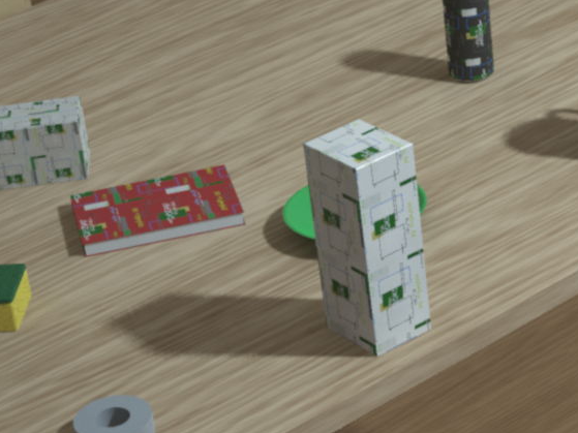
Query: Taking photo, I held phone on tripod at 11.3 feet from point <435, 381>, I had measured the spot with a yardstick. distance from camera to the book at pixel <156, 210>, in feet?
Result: 7.2
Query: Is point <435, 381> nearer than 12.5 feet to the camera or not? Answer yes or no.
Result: Yes.
